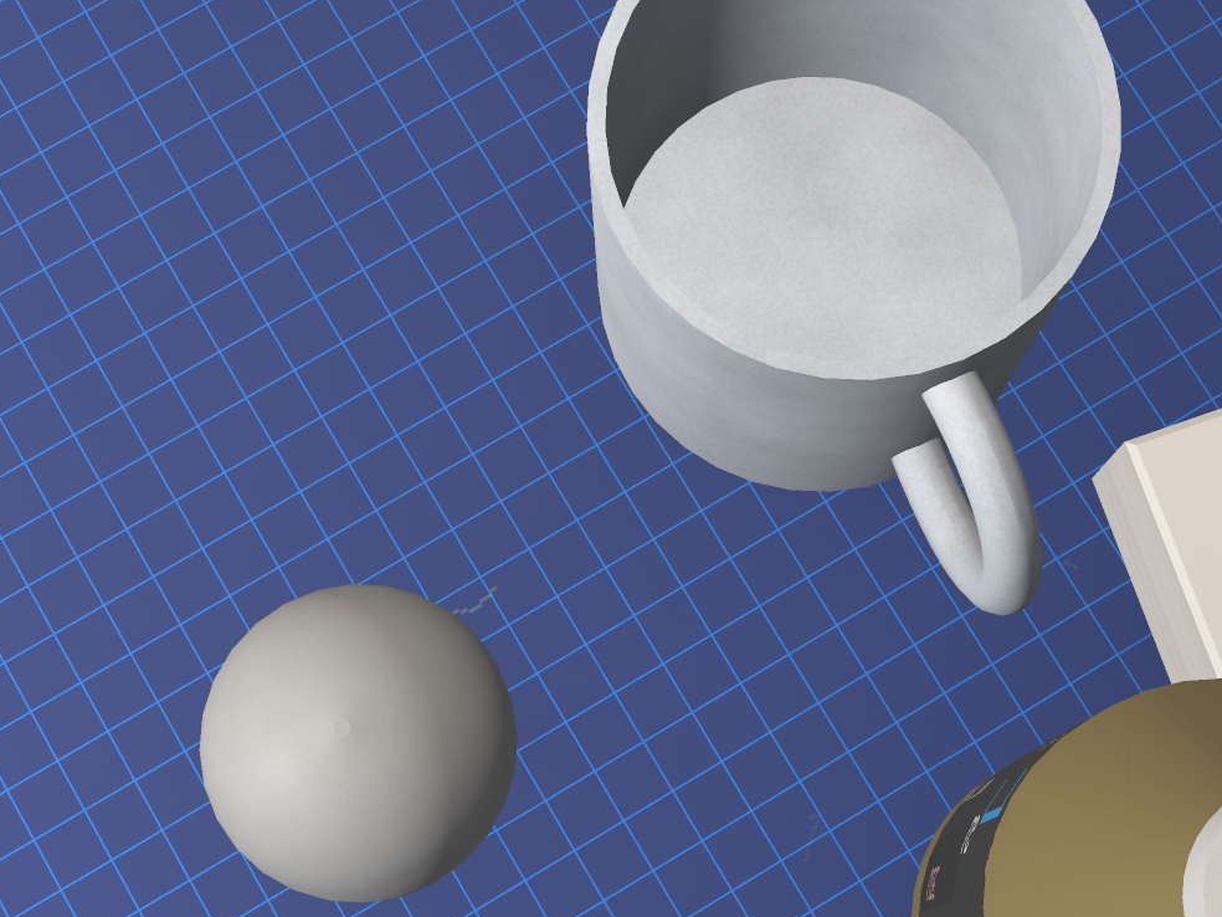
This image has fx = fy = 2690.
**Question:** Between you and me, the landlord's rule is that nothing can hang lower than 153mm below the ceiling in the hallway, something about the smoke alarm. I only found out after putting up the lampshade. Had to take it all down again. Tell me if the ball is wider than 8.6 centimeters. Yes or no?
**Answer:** No

